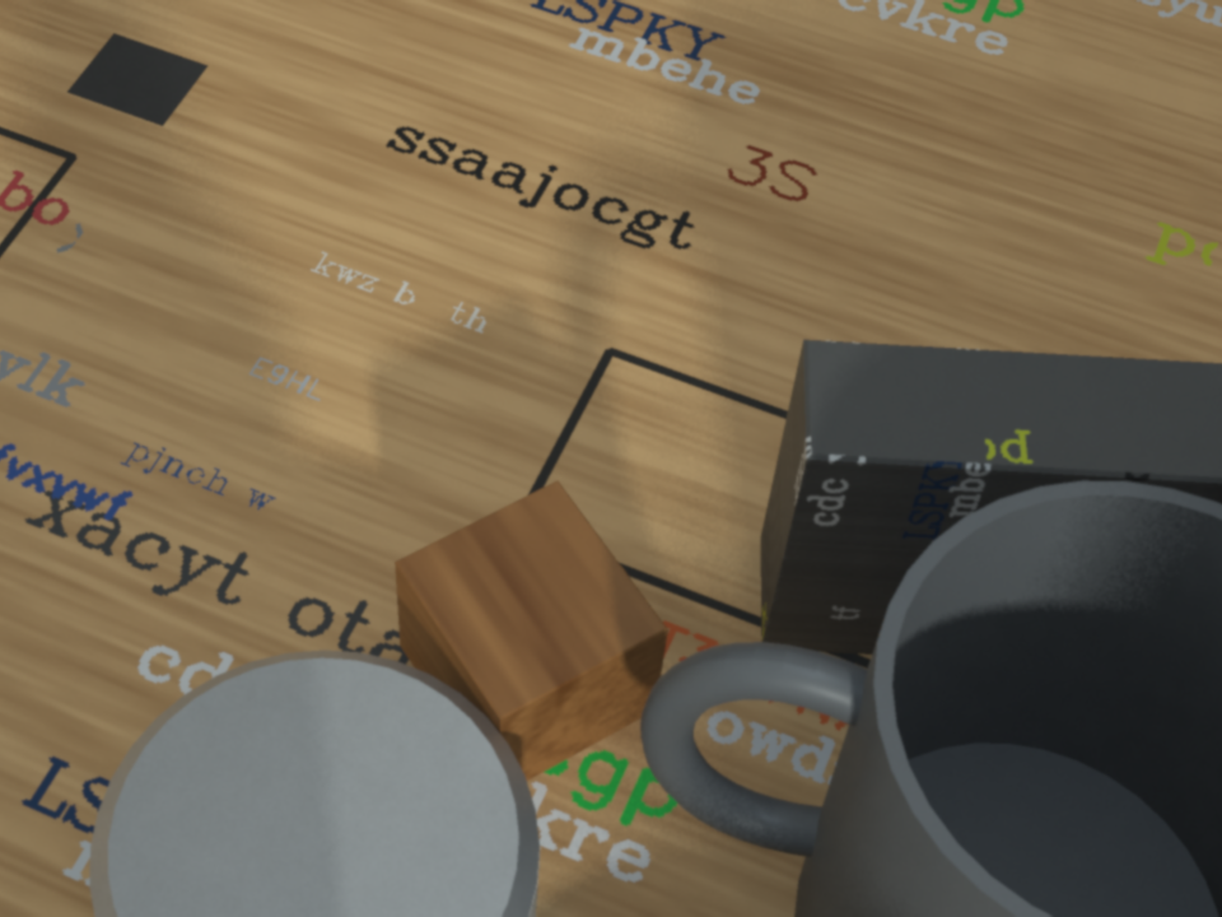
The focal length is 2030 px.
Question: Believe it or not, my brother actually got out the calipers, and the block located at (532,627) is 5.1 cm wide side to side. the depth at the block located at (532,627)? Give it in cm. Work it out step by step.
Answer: Physical span = 5.1 cm (given)
Opposite edges: (452, 688), (619, 565)
Apparent span = sqrt((619 - 452)^2 + (688 - 565)^2) = 207 px
Distance from the camera = focal length * physical span / apparent span = 2030 * 5.1 / 207 = 50.0 cm
